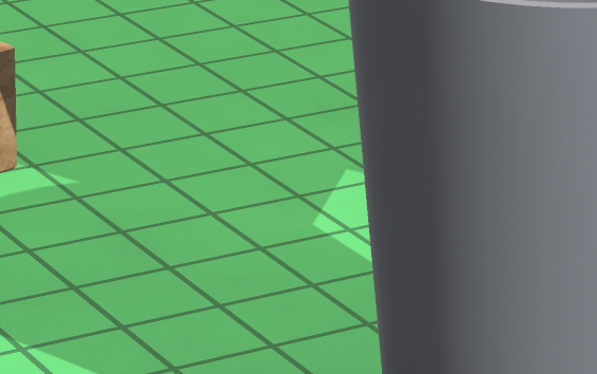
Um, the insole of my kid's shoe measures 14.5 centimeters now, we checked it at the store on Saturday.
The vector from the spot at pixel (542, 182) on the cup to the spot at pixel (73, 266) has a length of 18.5 centimeters.
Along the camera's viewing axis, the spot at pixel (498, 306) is 56 centimeters out.
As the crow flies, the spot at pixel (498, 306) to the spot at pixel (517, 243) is 1.5 centimeters.
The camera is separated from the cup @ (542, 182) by 54.6 centimeters.
